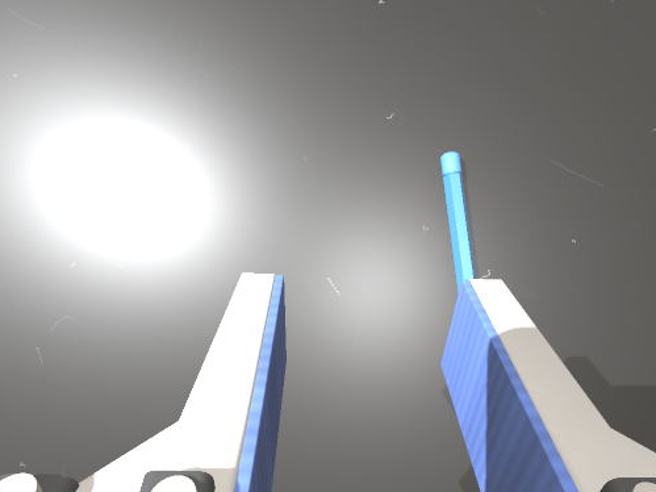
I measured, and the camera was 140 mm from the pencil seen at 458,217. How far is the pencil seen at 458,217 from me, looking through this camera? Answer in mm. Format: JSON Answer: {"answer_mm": 140}
